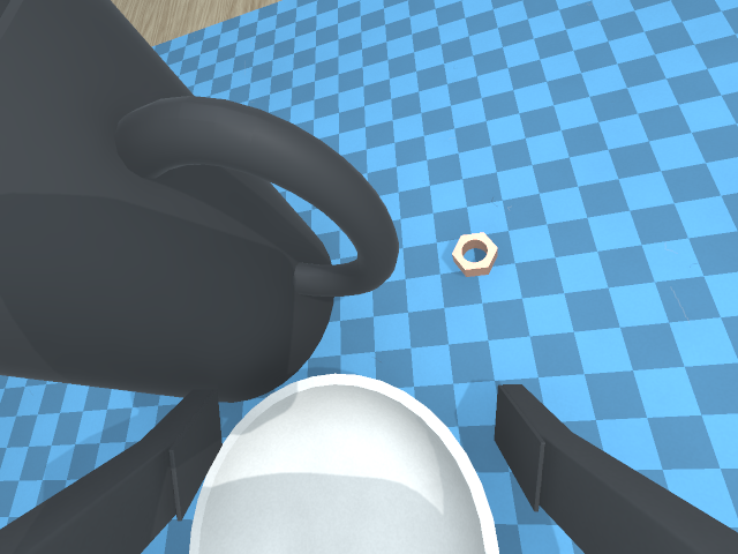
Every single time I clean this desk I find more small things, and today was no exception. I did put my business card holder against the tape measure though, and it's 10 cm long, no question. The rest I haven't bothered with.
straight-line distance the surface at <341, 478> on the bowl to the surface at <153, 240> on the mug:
8.8 cm
